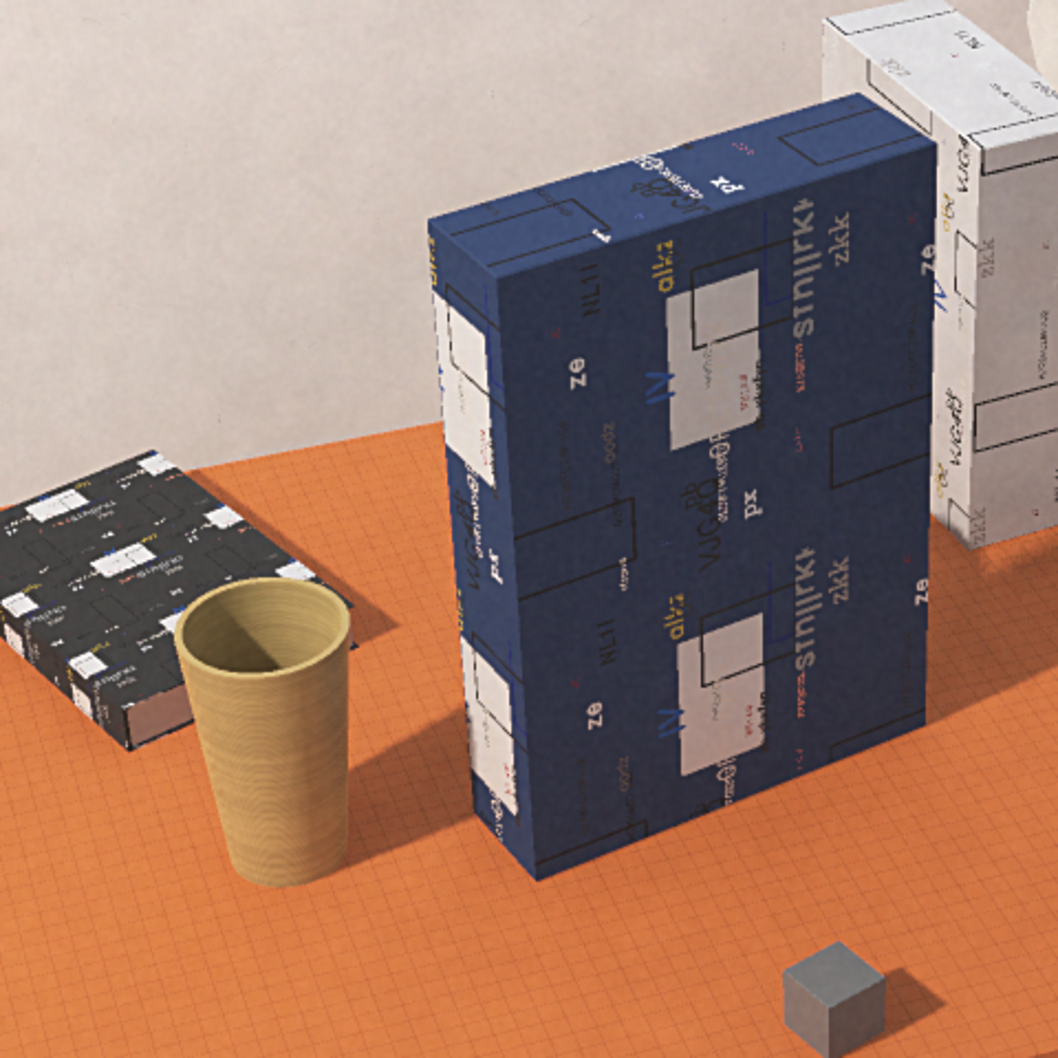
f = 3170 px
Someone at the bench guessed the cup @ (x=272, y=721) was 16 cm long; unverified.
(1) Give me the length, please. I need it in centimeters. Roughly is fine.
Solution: 12 cm
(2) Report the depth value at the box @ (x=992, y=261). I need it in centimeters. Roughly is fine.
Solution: 139 cm
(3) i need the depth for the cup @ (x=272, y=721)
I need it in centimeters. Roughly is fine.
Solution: 122 cm
